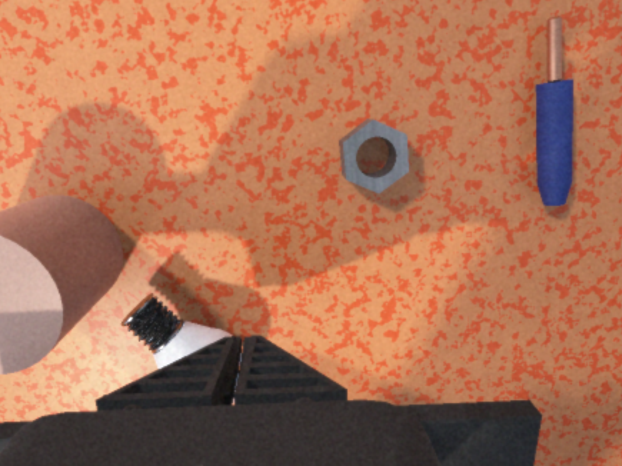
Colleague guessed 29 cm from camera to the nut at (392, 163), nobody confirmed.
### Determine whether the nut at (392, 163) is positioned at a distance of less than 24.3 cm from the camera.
yes

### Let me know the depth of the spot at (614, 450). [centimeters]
18.2 cm

